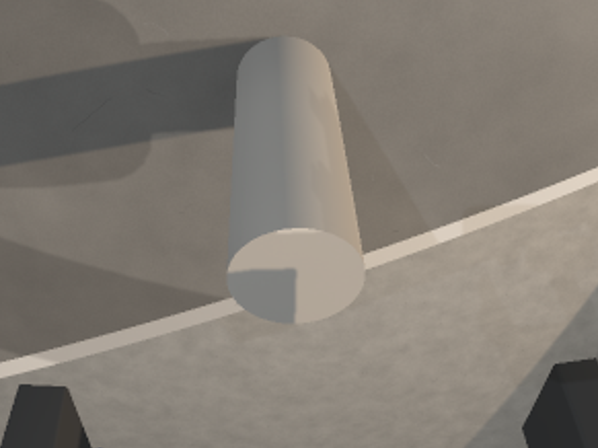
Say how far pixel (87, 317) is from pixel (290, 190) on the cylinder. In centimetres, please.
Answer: 16.6 cm.
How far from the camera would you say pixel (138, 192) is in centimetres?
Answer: 23.1 cm.
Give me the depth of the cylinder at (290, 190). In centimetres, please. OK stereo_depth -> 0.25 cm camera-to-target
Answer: It looks closer to 14 cm, so I'd double-check that 0.25 cm.
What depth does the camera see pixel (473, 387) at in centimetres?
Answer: 188.6 cm.
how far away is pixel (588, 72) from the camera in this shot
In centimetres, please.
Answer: 20.7 cm.
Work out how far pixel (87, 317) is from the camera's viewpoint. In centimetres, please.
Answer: 27.4 cm.
